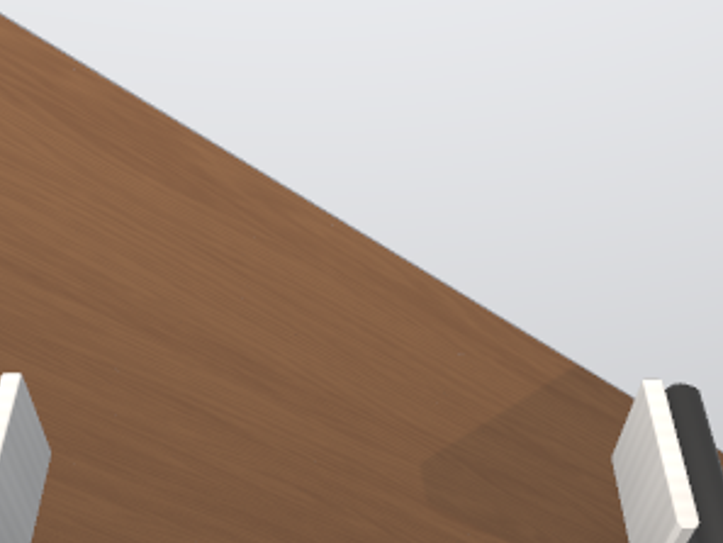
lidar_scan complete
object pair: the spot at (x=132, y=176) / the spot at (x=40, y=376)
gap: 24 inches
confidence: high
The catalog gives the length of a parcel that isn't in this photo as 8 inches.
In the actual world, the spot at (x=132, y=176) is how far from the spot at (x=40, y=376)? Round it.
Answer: 24 inches
